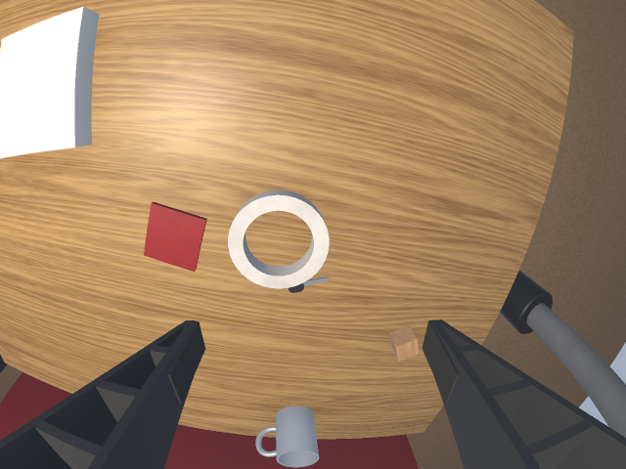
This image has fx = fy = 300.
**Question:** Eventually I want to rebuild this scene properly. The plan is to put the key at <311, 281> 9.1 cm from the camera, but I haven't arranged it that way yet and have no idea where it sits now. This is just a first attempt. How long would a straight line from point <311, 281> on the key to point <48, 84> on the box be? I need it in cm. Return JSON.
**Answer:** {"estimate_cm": 39.7}

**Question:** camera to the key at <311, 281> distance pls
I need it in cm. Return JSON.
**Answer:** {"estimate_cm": 36.3}

